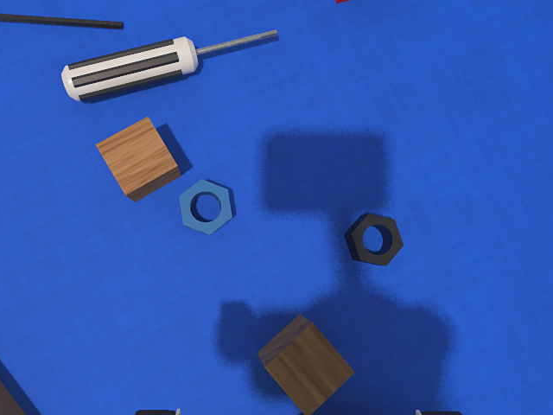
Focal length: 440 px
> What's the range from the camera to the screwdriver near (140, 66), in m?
0.224
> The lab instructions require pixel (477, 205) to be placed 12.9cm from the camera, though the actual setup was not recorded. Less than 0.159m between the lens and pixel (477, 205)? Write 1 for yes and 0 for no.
0
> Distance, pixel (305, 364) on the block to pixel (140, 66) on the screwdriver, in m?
0.17
